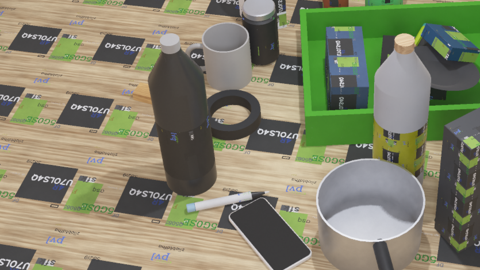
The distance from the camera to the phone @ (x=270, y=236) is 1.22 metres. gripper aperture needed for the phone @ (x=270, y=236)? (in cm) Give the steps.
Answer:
Depth = 122.0 cm (as stated)
Endpoints: (253, 249), (286, 222)
Span in the image = sqrt((286 - 253)^2 + (249 - 222)^2) = 43 px
Focal length ≈ 970 px
Actual span = depth * span in the image / focal length = 122.0 * 43 / 970 = 5.4 cm
